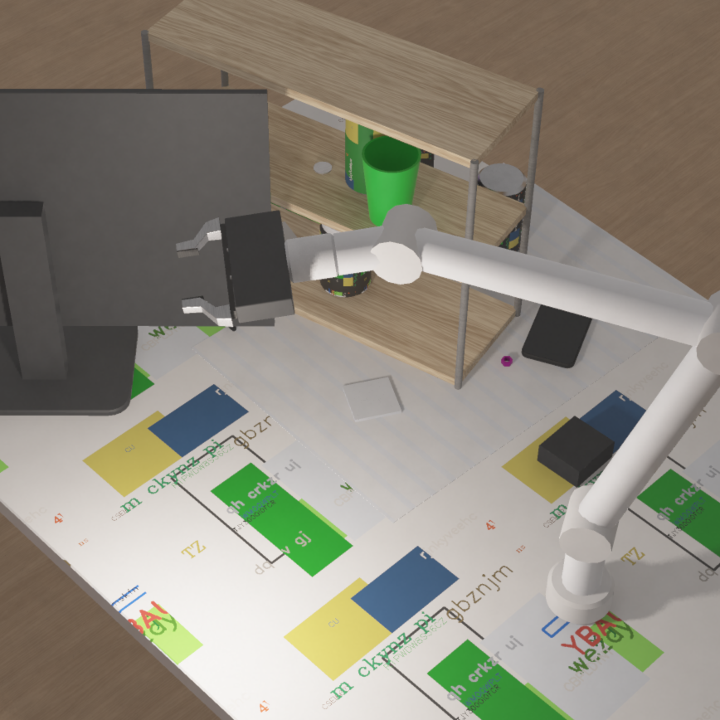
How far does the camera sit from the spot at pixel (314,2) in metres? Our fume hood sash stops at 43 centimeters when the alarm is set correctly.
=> Maybe 3.94 meters.
